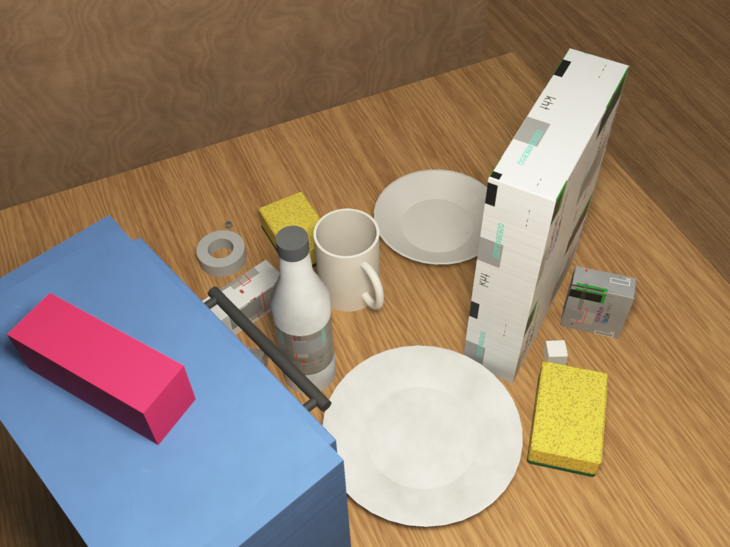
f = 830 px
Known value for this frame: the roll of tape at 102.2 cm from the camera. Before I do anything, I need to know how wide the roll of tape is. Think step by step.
Distance from the camera: about 102.2 cm (as stated)
Endpoints: (198, 259), (244, 247)
Apparent size = sqrt((244 - 198)^2 + (259 - 247)^2) = 48 px
True size = distance from the camera * apparent size / focal length = 102.2 * 48 / 830 = 5.9 cm
